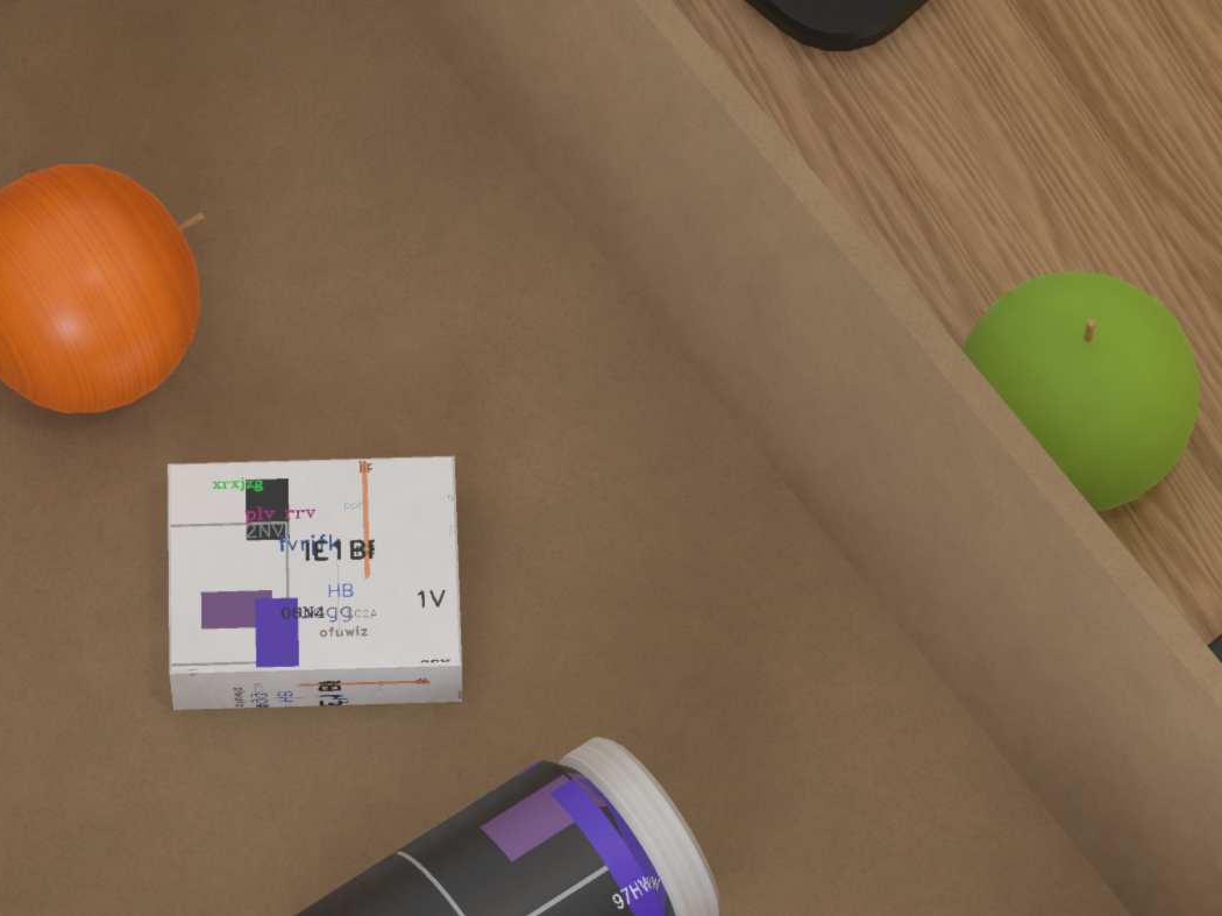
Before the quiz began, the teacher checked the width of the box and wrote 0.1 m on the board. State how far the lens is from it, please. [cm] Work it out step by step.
True size = 10.0 cm (as stated)
Opposite edges: (169, 587), (457, 578)
Apparent size = √((457 − 169)² + (587 − 578)²) = 288 px
Focal length ≈ 5360 px
Depth = focal length × true size / apparent size = 5360 × 10.0 / 288 = 186.1 cm
